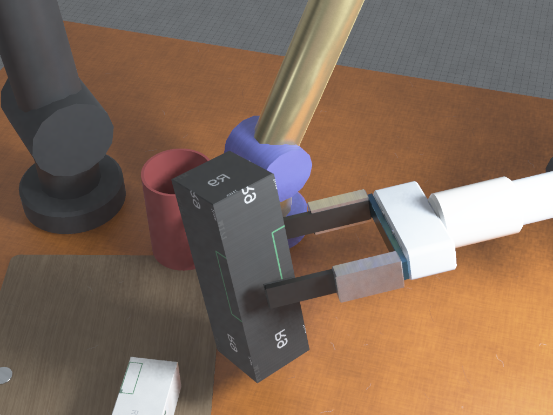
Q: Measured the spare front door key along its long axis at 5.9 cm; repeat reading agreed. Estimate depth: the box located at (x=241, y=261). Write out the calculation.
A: Actual size ≈ 20.9 cm
Opposite edges: (217, 156), (275, 371)
Size in the image = √((275 - 217)² + (371 - 156)²) = 223 px
Focal length ≈ 910 px
Distance = focal length × actual size / size in the image = 910 × 20.9 / 223 = 85.3 cm
